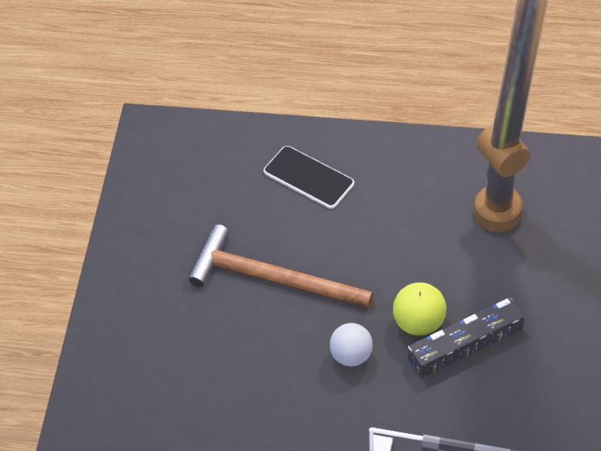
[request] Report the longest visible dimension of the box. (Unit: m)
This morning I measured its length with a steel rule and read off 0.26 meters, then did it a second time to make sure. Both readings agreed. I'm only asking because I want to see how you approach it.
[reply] 0.26 m
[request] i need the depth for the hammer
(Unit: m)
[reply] 3.56 m
